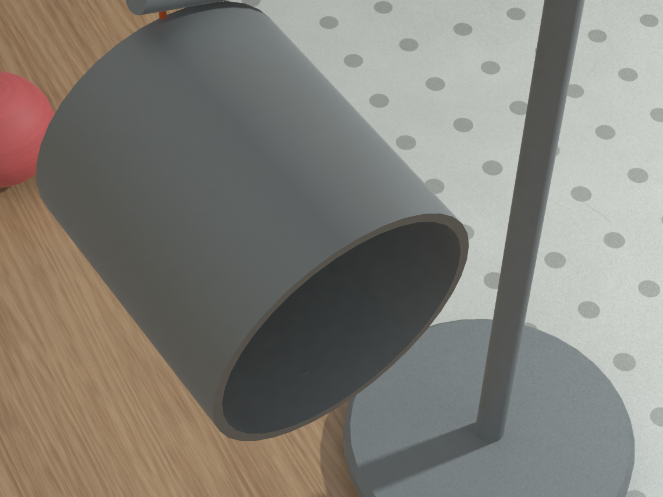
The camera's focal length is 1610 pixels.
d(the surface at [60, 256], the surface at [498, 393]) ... 26 cm.
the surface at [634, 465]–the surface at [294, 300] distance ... 35 cm.
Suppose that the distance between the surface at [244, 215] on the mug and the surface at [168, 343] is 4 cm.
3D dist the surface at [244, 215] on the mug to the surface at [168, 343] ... 4 cm.
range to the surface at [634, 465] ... 72 cm.
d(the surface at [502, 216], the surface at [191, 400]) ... 19 cm.
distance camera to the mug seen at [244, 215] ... 37 cm.
